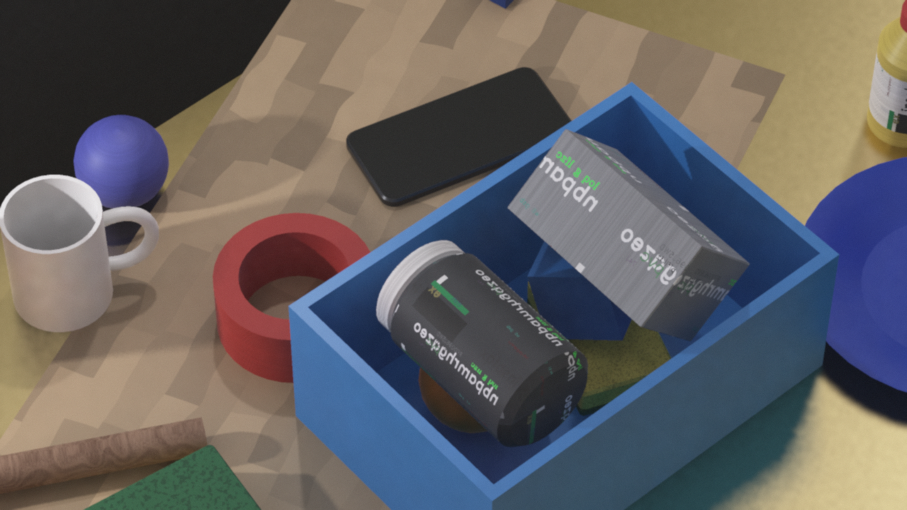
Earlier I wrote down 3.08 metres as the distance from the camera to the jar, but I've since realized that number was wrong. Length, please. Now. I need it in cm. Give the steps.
Distance ≈ 198.4 cm
Edge pixels: (397, 265), (565, 419)
Span in the image = √((565 − 397)² + (419 − 265)²) = 228 px
Focal length ≈ 3110 px
Real span = distance × span in the image / focal length = 198.4 × 228 / 3110 = 14.5 cm
